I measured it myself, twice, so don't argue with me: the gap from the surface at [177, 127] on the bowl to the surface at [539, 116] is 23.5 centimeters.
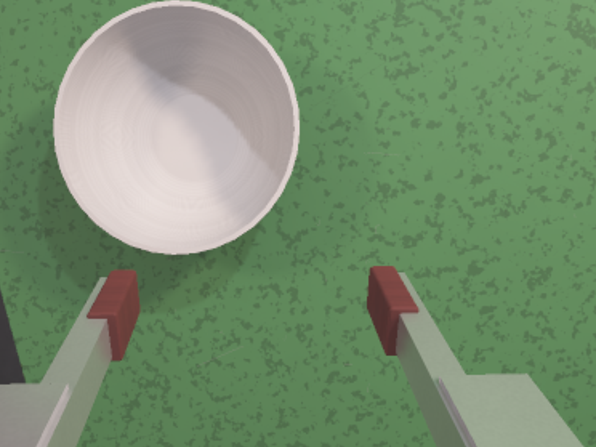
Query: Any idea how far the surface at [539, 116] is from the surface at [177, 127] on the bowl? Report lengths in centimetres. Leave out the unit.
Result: 23.5
